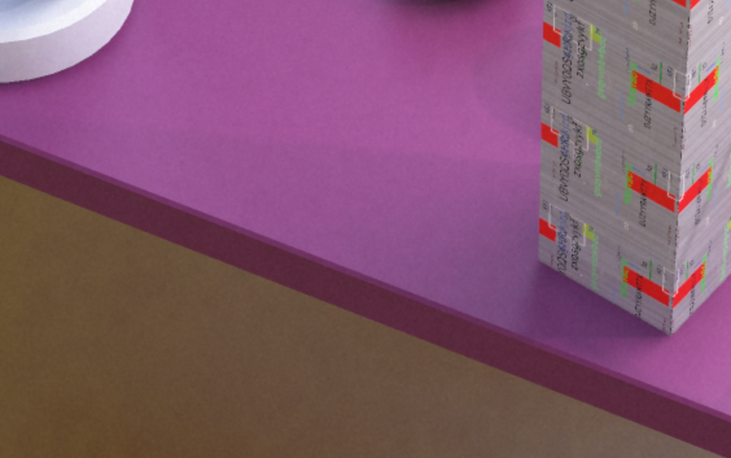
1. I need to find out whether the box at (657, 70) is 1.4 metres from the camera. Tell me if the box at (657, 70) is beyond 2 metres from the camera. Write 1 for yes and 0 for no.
0
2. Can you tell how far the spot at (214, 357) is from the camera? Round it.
2.6 metres
